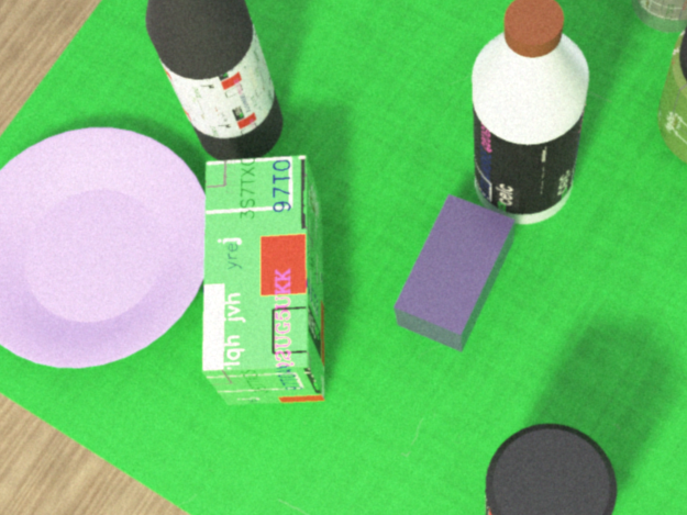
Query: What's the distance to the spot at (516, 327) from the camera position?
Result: around 30.8 inches
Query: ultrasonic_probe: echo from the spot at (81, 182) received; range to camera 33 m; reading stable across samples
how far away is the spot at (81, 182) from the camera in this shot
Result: Roughly 33.3 inches. The 33 m figure must have the wrong number or unit.
